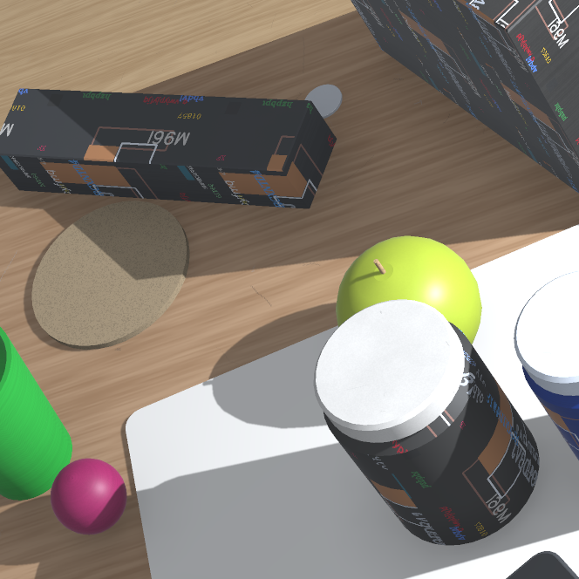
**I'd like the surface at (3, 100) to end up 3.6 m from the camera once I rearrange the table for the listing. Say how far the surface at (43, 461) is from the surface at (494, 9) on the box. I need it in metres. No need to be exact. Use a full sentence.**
A straight line from the surface at (494, 9) on the box to the surface at (43, 461) would be 0.4 m long.

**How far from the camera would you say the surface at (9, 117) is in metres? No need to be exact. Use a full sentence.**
The camera depth at the surface at (9, 117) is 1.7 m.

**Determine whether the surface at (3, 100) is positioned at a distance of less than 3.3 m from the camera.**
yes

